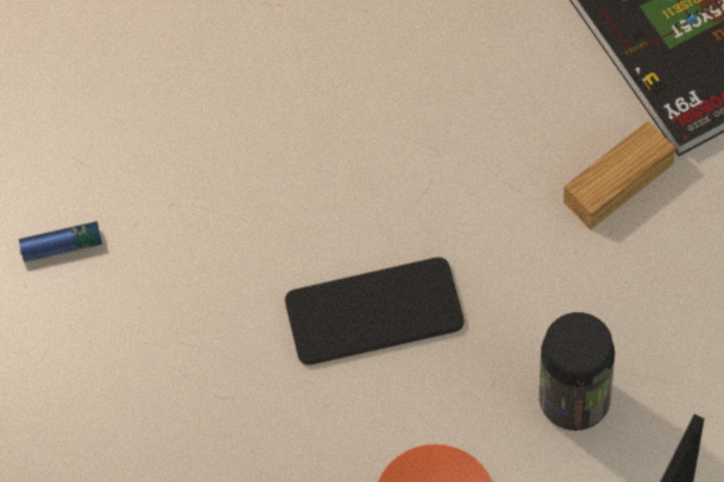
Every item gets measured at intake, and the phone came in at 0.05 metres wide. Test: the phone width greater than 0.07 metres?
no
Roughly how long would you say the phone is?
0.11 metres
